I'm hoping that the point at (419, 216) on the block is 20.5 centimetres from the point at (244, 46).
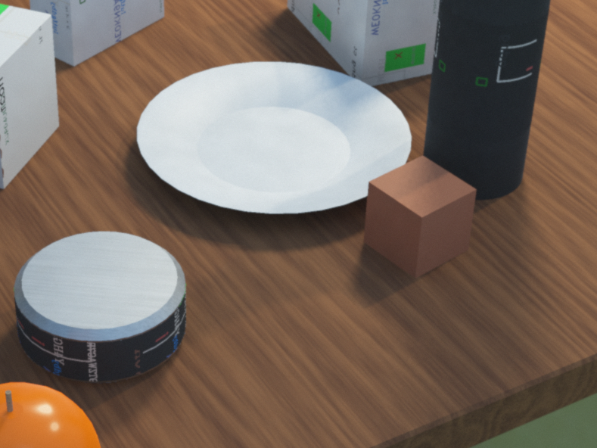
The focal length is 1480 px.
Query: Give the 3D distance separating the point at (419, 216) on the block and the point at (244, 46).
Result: ~26.3 centimetres
